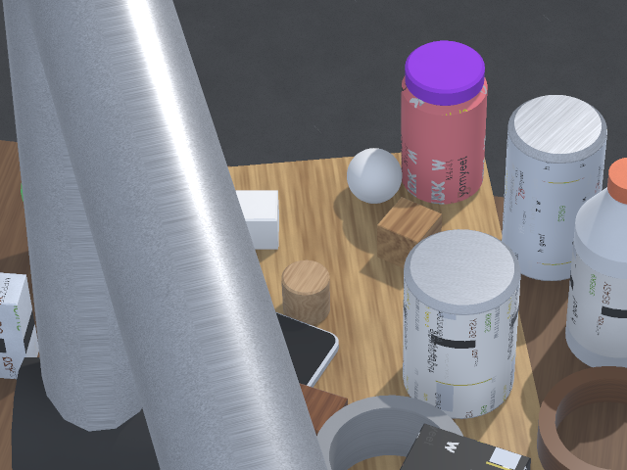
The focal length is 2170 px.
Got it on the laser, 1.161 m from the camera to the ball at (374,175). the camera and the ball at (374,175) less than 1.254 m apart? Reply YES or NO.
YES.
